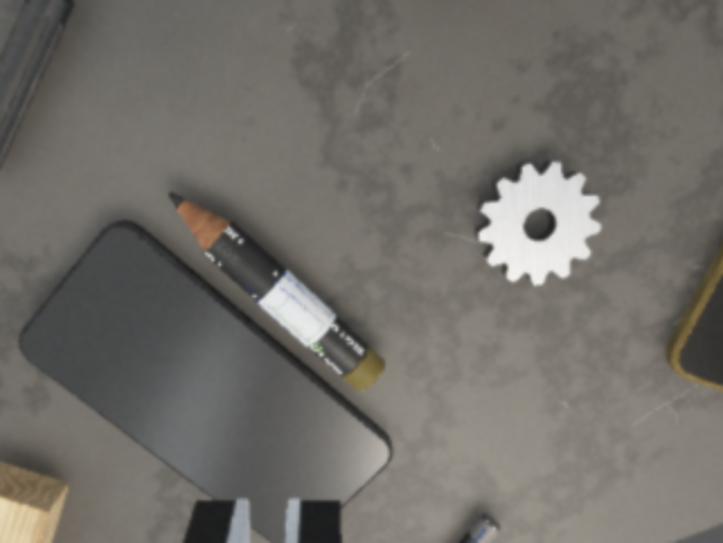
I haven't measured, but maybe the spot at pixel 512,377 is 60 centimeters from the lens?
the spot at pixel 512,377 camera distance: 28 centimeters
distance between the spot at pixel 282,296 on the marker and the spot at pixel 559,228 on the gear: 11 centimeters
